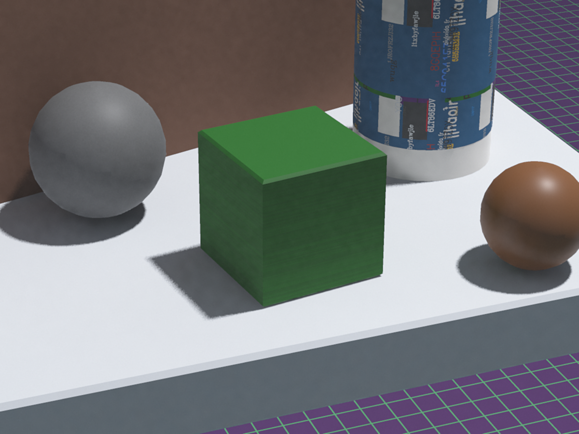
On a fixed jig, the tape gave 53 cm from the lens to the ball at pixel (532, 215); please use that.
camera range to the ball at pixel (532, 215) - 53 cm
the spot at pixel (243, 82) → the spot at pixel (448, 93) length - 9.2 cm
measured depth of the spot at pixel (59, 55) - 58.9 cm
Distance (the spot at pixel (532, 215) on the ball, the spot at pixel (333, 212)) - 6.8 cm
